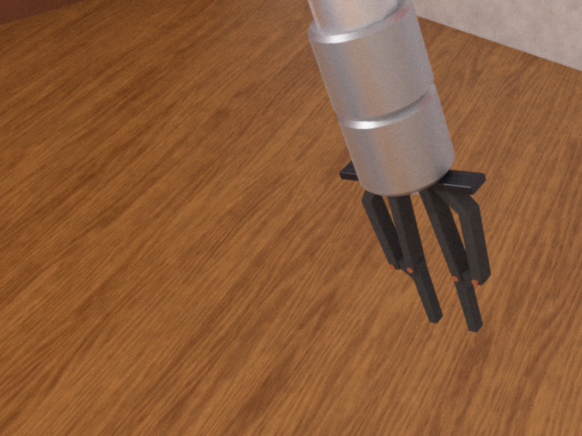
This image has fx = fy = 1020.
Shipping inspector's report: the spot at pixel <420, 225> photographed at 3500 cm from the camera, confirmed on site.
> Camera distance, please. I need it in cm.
That 3500 cm doesn't fit this picture. I'd estimate 229.3 cm.
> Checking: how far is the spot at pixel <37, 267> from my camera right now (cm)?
227.6 cm
